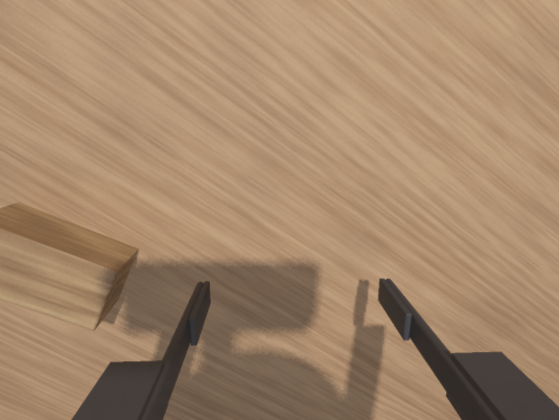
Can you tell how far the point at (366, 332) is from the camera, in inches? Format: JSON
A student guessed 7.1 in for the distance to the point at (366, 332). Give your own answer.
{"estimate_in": 6.6}
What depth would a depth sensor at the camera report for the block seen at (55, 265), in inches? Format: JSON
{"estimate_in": 4.8}
